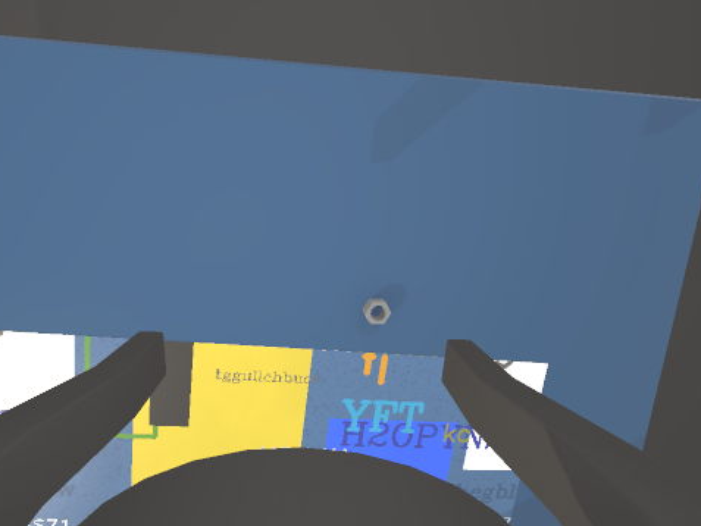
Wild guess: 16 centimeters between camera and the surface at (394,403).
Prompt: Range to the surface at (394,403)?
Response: Roughly 21.8 centimeters.

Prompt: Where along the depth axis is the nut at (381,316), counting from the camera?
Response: Roughly 20.2 centimeters.

